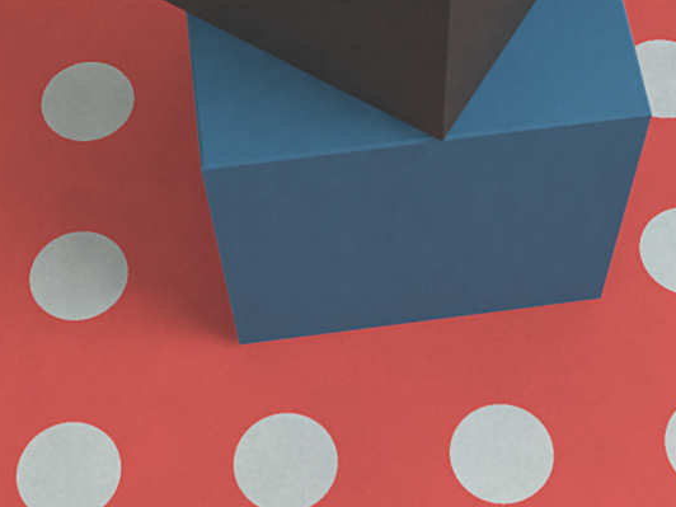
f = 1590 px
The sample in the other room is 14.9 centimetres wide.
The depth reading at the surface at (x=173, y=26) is 26.7 centimetres.
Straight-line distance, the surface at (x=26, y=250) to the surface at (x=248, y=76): 6.8 centimetres.
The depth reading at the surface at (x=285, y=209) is 20.4 centimetres.
